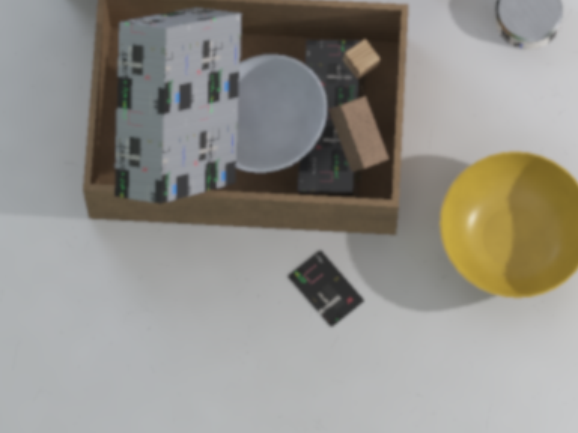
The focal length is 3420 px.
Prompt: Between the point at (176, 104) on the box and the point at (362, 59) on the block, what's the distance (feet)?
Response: 0.9

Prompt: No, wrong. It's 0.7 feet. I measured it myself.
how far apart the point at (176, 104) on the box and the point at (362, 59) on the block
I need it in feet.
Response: 0.7

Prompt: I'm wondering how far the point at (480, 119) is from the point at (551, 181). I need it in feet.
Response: 0.3

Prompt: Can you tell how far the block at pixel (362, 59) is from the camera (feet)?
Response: 10.2

